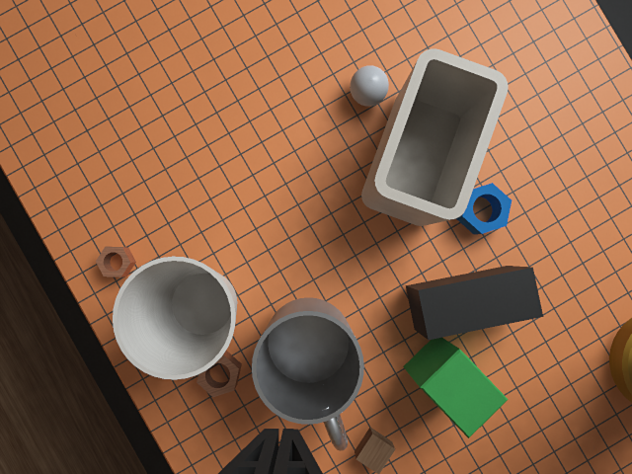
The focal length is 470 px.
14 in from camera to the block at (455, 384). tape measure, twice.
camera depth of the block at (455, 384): 14 in
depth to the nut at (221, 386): 16 in
